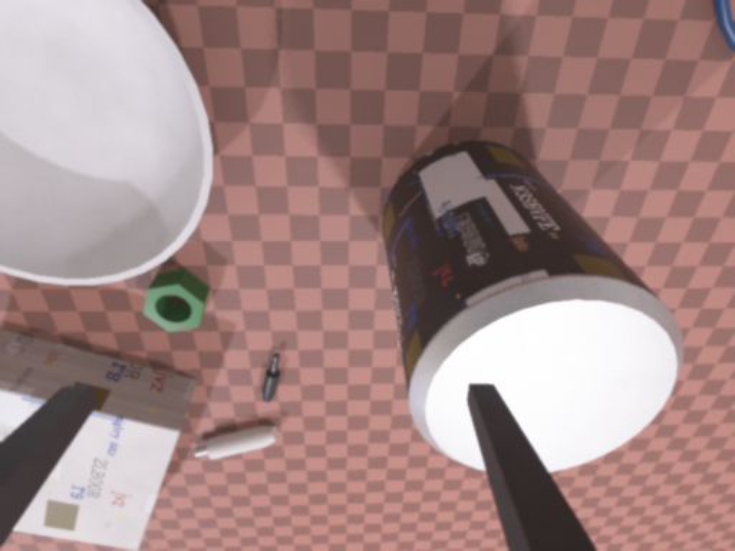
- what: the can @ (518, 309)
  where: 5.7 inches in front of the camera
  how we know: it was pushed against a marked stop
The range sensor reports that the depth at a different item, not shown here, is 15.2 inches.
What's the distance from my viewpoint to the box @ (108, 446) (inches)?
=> The depth is 12.6 inches.
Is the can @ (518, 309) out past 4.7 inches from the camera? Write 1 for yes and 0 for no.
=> 1
